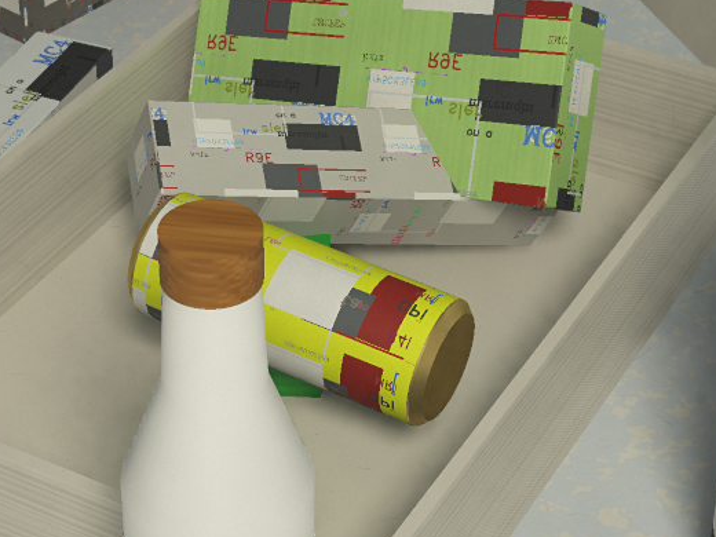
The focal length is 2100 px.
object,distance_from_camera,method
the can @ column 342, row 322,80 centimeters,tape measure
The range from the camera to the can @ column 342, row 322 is 80 centimeters.
